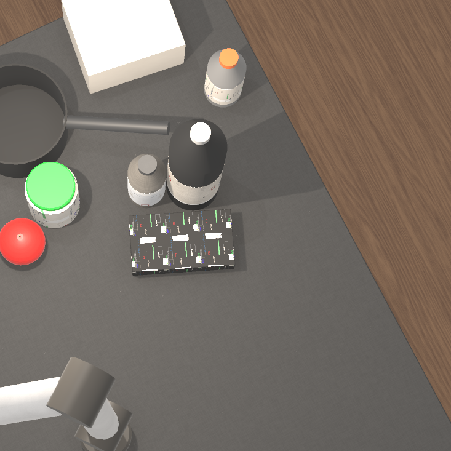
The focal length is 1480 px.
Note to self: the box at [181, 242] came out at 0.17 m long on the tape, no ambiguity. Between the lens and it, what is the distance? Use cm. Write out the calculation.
True size ≈ 17.0 cm, as given
Endpoints: (130, 245), (232, 238)
Apparent size = √((232 − 130)² + (245 − 238)²) = 102 px
Depth = focal length × true size ÷ apparent size = 1480 × 17.0 ÷ 102 = 246.7 cm
